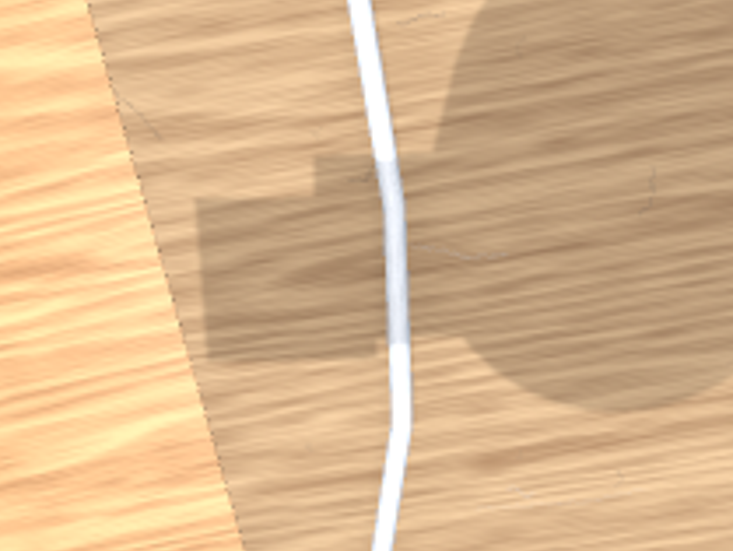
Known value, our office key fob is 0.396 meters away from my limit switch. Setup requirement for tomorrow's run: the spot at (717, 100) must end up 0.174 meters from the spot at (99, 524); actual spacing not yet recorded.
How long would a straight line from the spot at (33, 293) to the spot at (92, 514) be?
0.063 meters

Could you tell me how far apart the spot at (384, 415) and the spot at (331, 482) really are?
0.024 meters

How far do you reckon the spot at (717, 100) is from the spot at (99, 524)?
0.201 meters

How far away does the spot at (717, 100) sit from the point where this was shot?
0.21 meters

